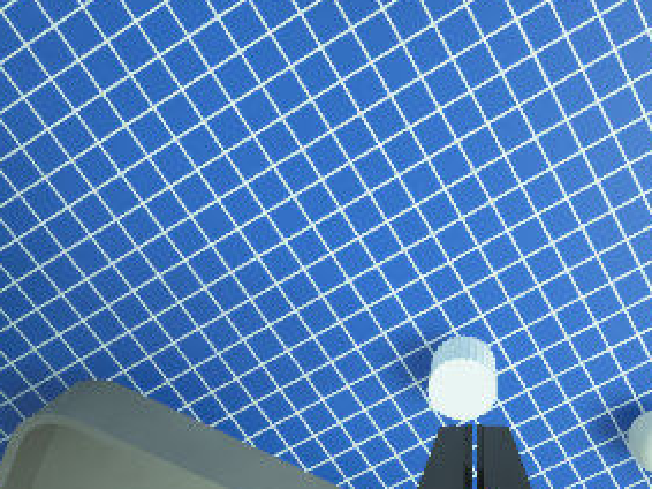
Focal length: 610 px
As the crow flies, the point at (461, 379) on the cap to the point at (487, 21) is 10.7cm.
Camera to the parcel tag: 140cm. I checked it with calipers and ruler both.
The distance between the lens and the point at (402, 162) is 19.1cm.
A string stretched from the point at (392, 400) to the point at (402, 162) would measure 8.3cm.
